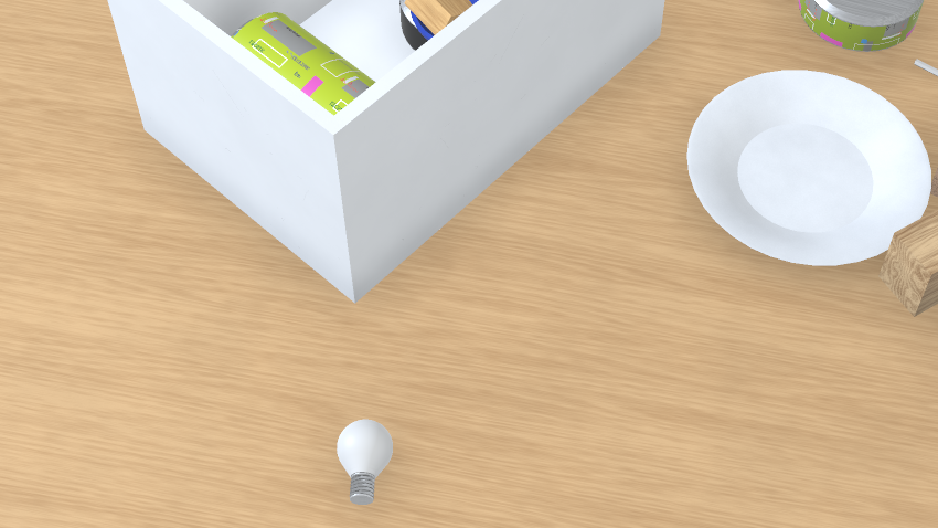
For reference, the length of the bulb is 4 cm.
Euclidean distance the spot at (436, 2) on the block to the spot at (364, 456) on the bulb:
26 cm
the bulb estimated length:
4 cm
